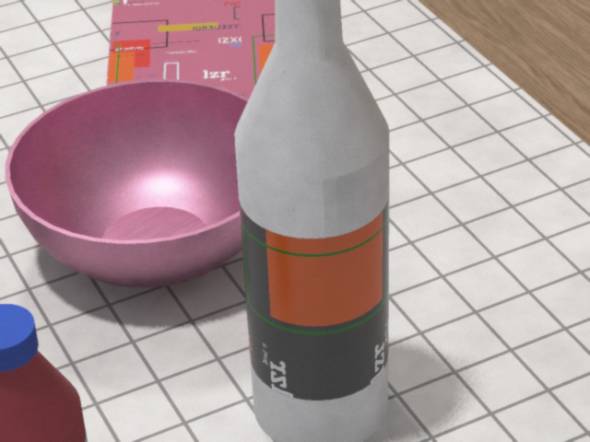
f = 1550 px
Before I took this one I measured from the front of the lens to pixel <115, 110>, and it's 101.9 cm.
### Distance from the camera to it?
101.9 cm.

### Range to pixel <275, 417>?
84 cm.

